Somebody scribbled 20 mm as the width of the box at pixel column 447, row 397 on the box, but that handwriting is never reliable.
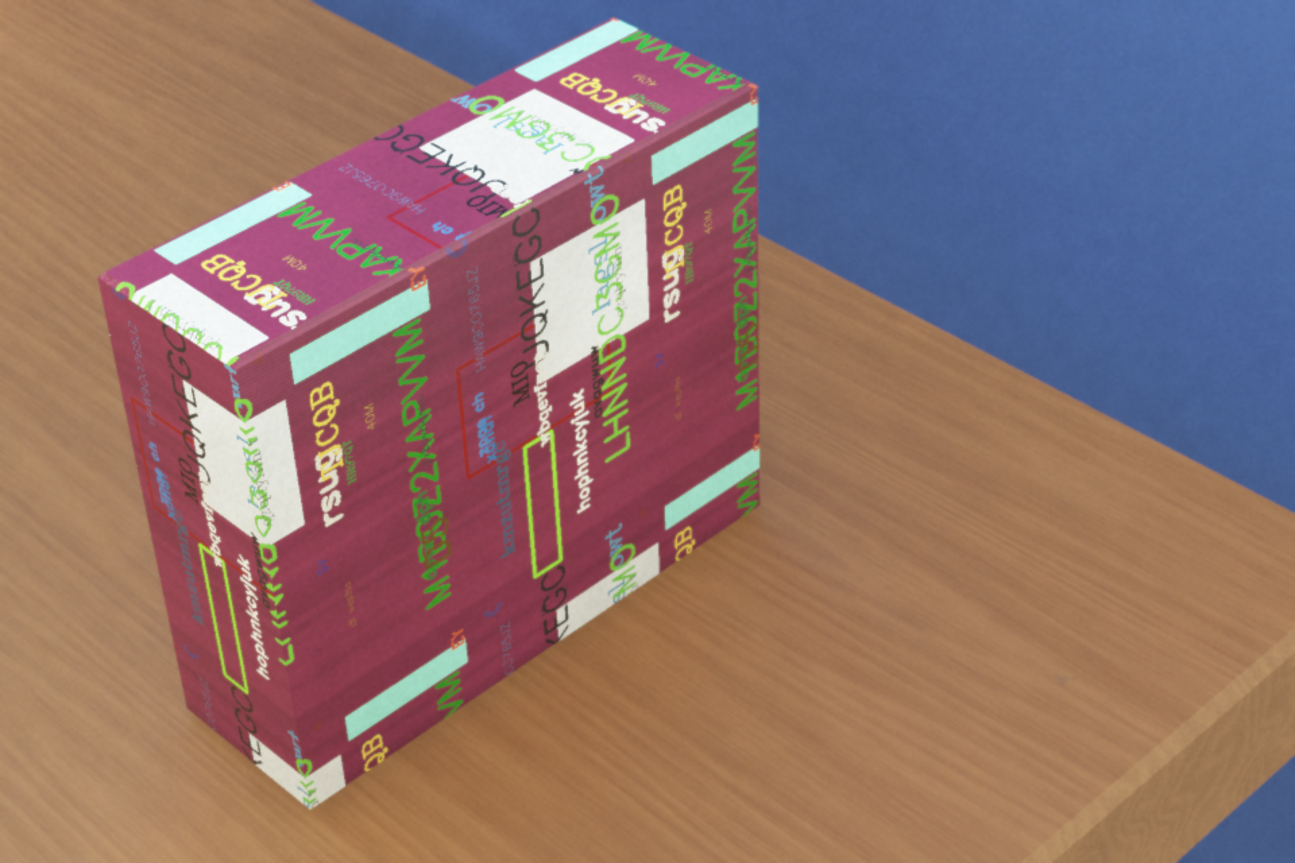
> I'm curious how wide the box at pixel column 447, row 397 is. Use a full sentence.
The physical width of the box at pixel column 447, row 397 comes out to 95 mm.
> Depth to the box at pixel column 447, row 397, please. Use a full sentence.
The depth of the box at pixel column 447, row 397 is 319 mm.
